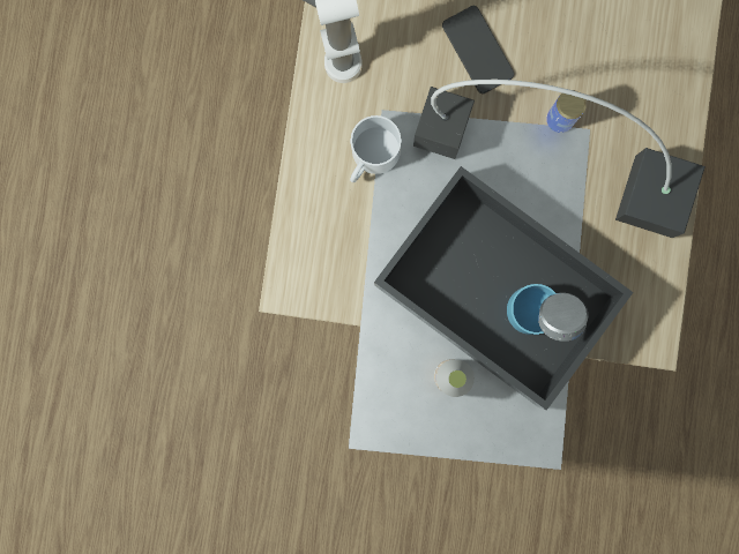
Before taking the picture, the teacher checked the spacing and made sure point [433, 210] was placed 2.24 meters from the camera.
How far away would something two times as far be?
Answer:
Going by the figure you gave, it's 4.48 meters.
